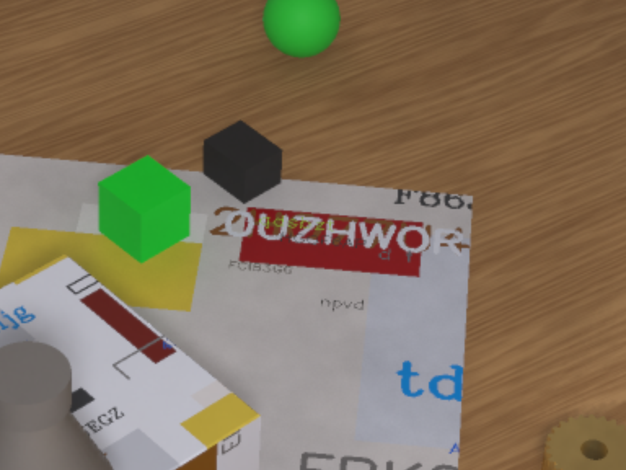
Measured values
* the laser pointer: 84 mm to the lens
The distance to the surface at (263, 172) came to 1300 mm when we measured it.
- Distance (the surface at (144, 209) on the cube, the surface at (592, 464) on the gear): 264 mm
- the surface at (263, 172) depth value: 1300 mm
